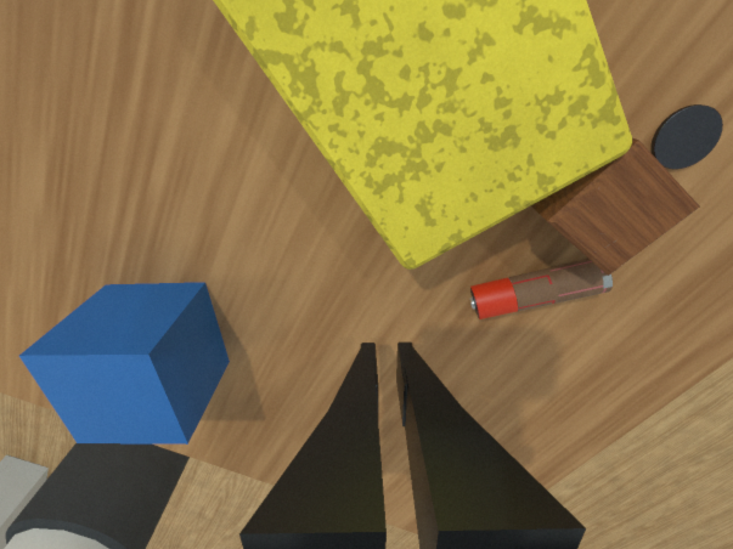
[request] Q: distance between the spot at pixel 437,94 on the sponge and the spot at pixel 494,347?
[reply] about 12.3 cm
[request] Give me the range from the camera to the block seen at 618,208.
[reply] about 11.1 cm
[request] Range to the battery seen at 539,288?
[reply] about 14.6 cm
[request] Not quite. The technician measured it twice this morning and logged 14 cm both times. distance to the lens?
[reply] 14 cm
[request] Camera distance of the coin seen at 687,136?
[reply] about 12.2 cm
